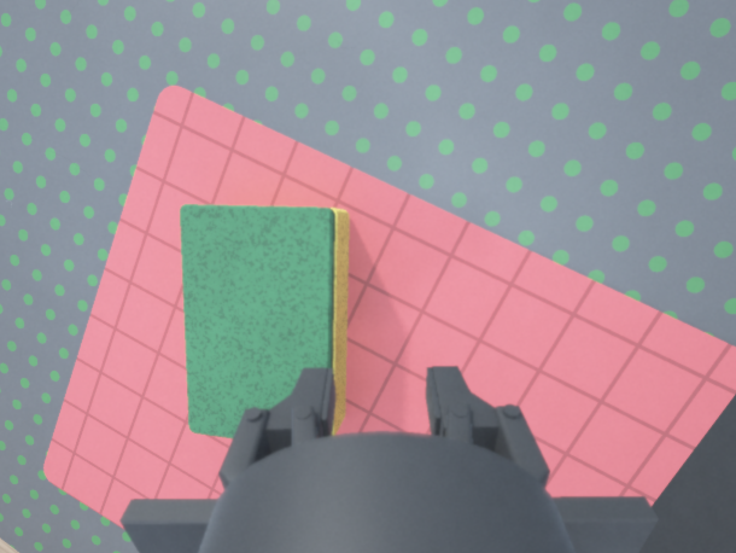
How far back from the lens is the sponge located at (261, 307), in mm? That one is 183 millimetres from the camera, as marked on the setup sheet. 183 millimetres.
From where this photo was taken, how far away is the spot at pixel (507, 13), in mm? Approx. 180 millimetres.
